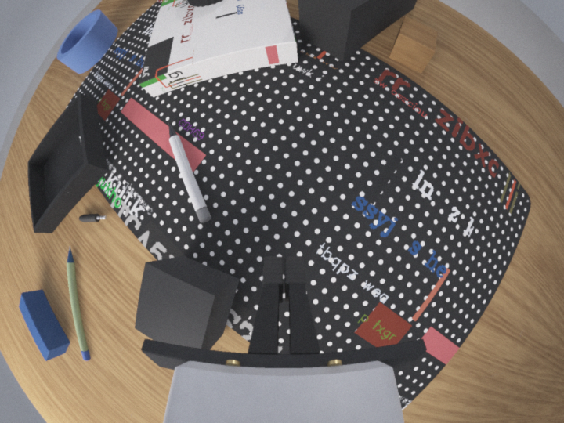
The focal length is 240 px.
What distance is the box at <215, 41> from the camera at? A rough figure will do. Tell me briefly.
Maybe 16 centimeters.
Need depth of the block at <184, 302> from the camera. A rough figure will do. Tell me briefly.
12 centimeters, roughly.
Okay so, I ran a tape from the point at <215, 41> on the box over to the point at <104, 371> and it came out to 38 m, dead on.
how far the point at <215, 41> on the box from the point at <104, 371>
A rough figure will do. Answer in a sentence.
I think there's been a mix-up: it looks like 38 centimeters, not 38 m.
